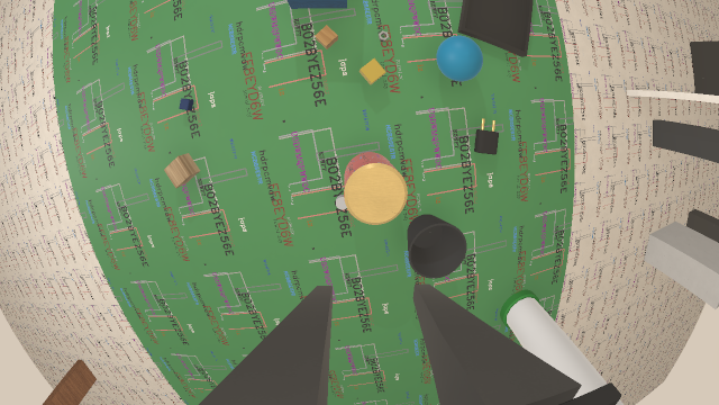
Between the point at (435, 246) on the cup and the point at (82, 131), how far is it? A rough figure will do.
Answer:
71 centimetres
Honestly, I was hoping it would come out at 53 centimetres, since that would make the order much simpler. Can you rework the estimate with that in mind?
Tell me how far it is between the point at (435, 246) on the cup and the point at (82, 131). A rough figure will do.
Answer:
71 centimetres
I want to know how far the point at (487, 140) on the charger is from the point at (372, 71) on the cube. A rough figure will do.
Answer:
20 centimetres
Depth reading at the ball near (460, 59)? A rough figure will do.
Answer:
34 centimetres
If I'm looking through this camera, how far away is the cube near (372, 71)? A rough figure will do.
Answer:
37 centimetres
